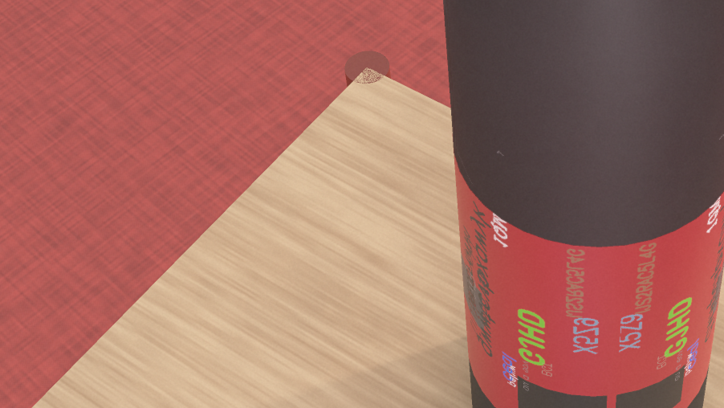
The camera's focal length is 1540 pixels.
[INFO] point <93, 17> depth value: 1198 mm
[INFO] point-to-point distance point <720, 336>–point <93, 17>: 715 mm
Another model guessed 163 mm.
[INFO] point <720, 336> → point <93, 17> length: 715 mm
